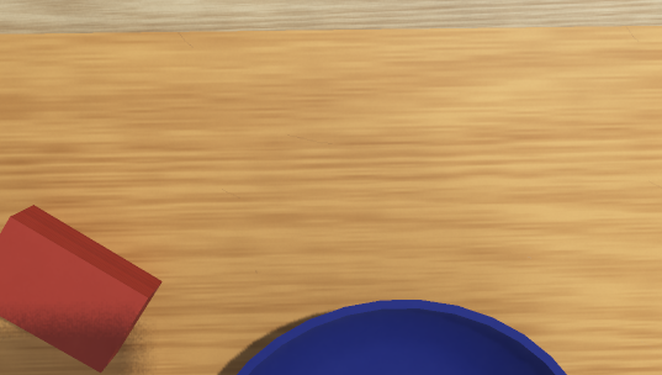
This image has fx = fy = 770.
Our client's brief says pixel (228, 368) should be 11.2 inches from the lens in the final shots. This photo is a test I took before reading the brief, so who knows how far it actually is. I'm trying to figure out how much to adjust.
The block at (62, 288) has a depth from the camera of 10.8 inches.
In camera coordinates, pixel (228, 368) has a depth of 11.7 inches.
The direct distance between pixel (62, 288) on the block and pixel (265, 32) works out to 4.4 inches.
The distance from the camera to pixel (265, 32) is 10.7 inches.
